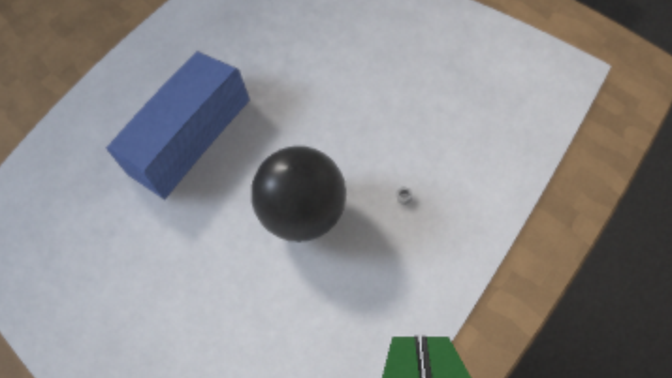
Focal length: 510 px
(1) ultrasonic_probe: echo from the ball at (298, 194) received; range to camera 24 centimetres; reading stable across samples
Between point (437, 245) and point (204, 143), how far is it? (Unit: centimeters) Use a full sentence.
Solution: In the real scene, point (204, 143) and point (437, 245) are separated by 15.5 centimetres, point to point.
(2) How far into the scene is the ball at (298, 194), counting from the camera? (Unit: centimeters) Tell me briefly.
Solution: The ball at (298, 194) sits 24 centimetres from the camera.
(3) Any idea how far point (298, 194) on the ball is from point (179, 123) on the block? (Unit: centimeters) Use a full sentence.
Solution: A straight line from point (298, 194) on the ball to point (179, 123) on the block would be 9.8 centimetres long.
